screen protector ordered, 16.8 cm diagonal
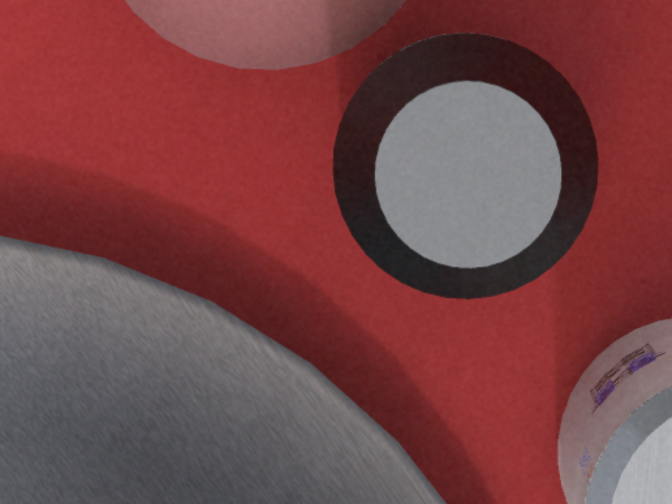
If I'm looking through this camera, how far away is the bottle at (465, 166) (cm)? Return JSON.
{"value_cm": 64.9}
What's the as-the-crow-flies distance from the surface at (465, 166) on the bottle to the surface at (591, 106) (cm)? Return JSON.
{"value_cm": 14.6}
